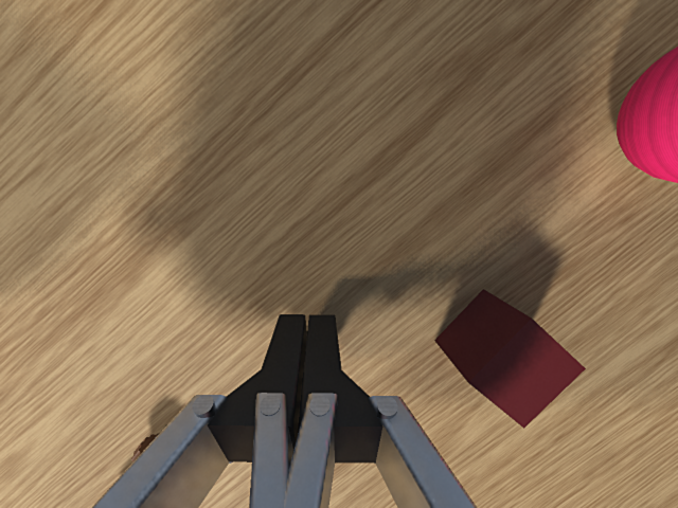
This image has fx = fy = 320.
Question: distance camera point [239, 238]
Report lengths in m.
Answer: Roughly 0.103 metres

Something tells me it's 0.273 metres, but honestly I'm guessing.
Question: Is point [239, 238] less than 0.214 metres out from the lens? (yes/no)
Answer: Yes

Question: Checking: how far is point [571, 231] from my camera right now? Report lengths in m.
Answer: Roughly 0.113 metres

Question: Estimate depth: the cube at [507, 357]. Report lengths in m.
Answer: Roughly 0.091 metres

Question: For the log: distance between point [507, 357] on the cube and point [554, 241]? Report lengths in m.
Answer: Roughly 0.049 metres

